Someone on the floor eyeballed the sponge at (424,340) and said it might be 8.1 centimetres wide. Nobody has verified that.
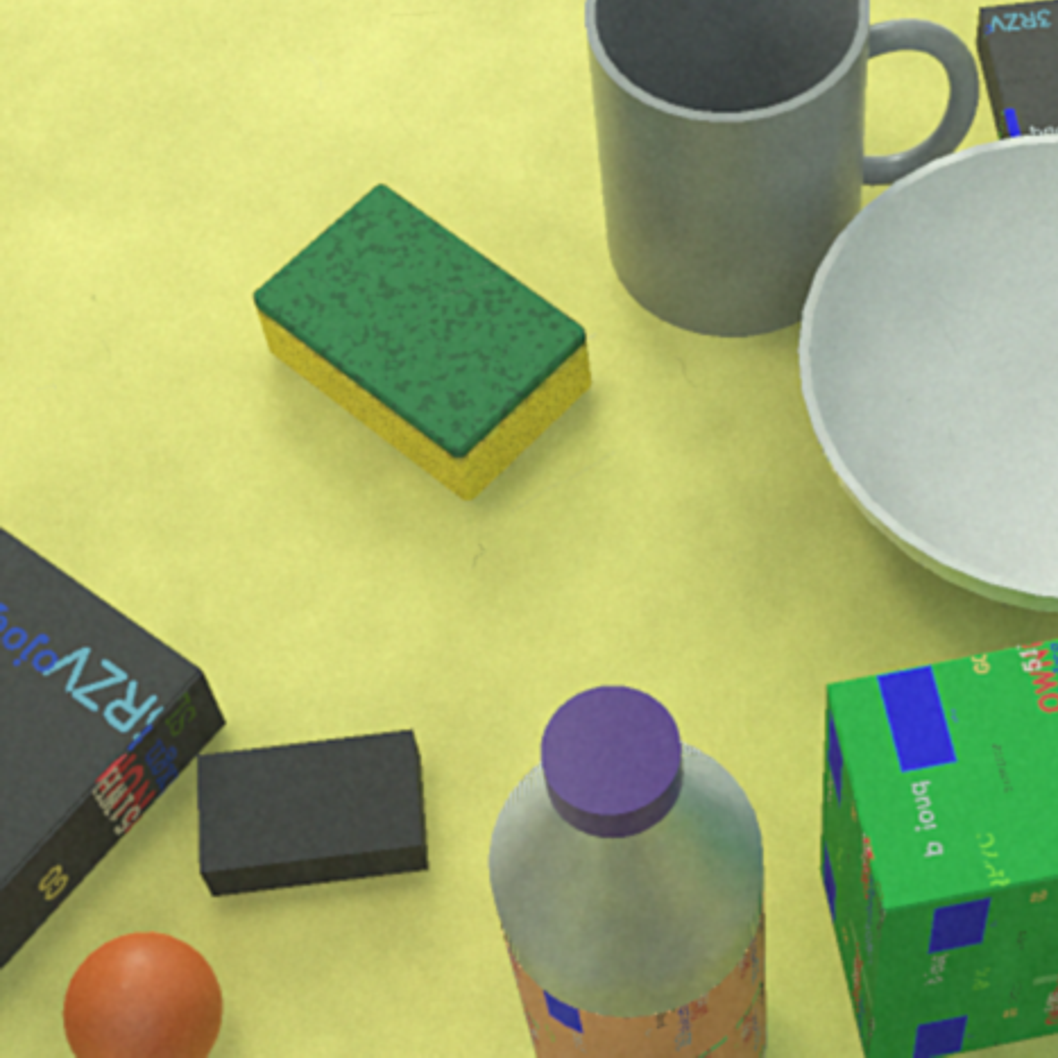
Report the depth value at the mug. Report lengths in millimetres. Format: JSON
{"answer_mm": 743}

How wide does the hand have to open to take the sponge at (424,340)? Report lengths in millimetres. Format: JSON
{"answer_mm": 65}

